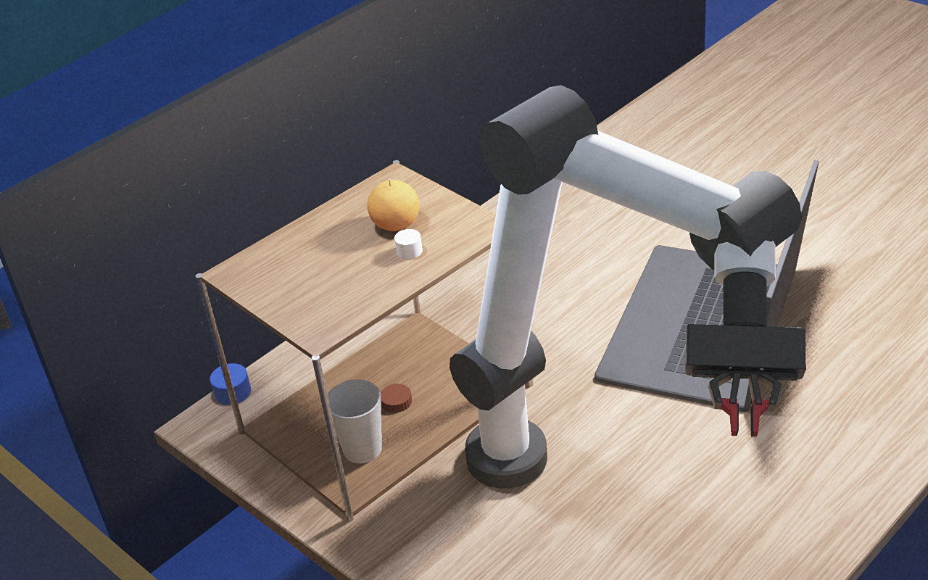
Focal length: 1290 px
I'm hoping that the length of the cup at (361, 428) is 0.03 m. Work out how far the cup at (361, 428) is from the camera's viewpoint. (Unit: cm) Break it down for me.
True size ≈ 12.2 cm
Opposite edges: (351, 379), (367, 462)
Size in pixels = √((367 - 351)² + (462 - 379)²) = 85 px
Distance from the camera = focal length · true size / size in pixels = 1290 · 12.2 / 85 = 185.2 cm
